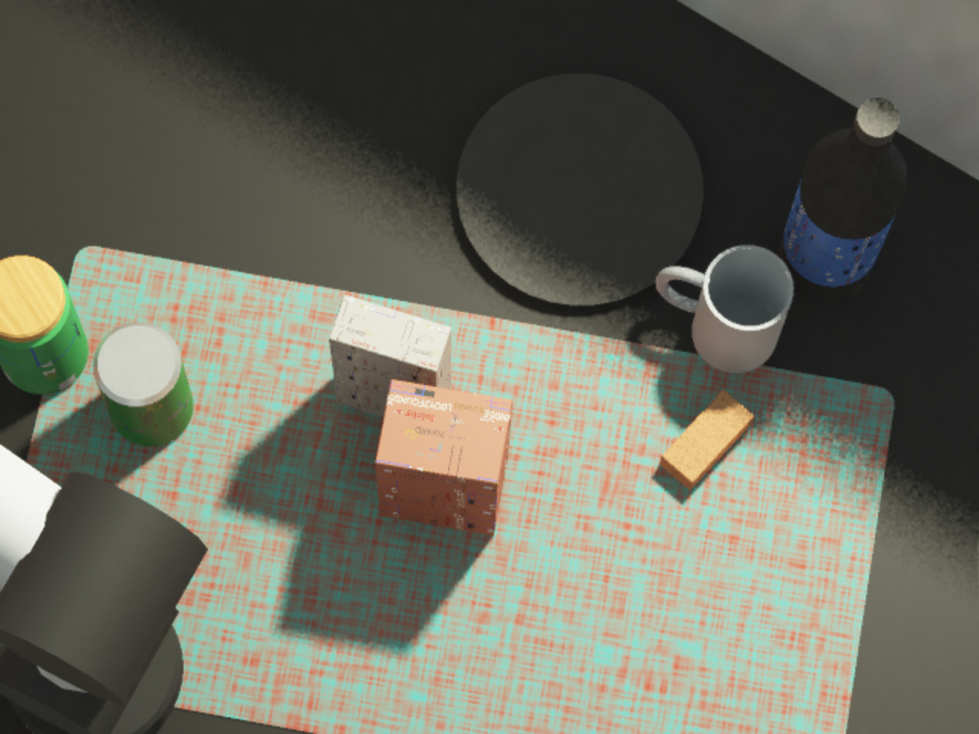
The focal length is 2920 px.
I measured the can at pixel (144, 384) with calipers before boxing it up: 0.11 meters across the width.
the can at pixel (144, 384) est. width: 0.11 meters
